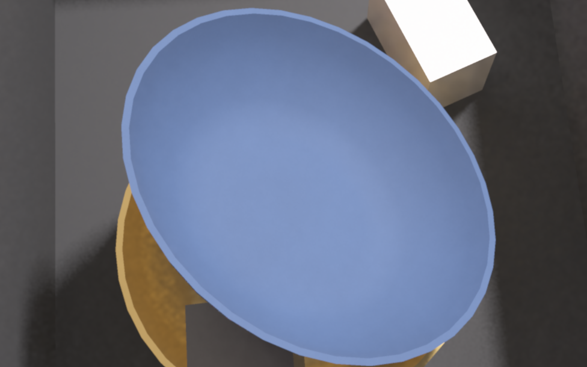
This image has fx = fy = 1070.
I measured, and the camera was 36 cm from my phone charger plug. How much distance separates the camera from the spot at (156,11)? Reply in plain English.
Estimated at 59.3 cm.
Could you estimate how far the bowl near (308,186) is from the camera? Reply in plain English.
Around 47.2 cm.
